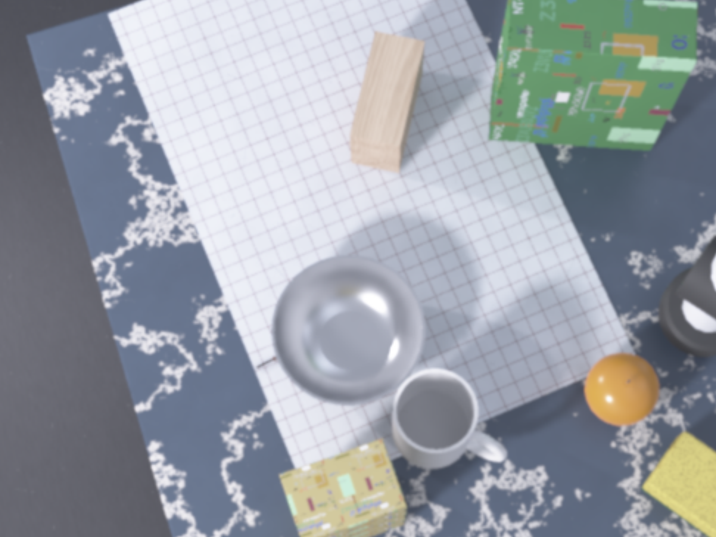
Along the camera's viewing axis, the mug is 1.374 meters out.
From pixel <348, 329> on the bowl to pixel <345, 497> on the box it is 0.24 meters.
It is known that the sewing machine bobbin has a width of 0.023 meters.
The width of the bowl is 0.144 meters.
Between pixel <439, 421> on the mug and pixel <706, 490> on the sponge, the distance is 0.254 meters.
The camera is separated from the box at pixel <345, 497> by 1.199 meters.
